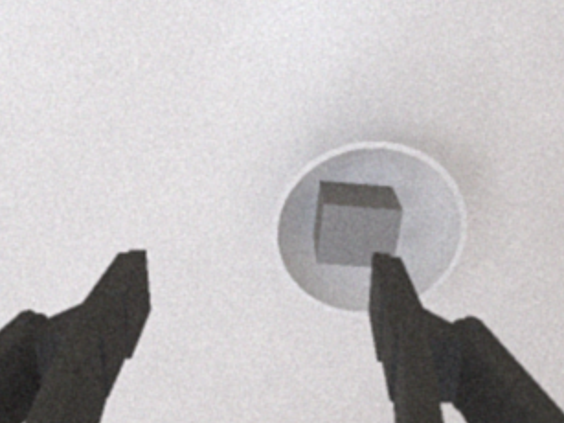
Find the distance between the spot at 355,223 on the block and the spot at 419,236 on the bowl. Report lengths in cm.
4.9 centimetres.
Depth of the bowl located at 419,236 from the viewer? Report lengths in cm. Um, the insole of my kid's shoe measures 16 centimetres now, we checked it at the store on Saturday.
30.5 centimetres.
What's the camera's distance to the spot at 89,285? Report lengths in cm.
32.7 centimetres.
